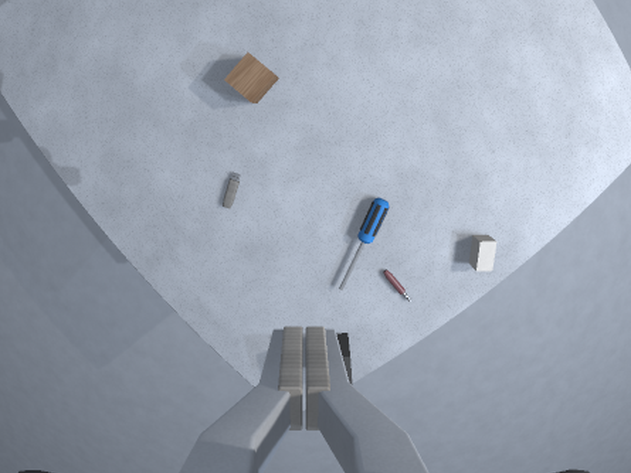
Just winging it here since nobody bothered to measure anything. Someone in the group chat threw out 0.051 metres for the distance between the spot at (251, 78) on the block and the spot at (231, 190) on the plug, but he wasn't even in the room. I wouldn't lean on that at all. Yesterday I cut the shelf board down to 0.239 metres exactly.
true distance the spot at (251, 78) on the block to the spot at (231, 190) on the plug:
0.112 metres.
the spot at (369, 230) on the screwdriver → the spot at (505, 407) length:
1.361 metres.
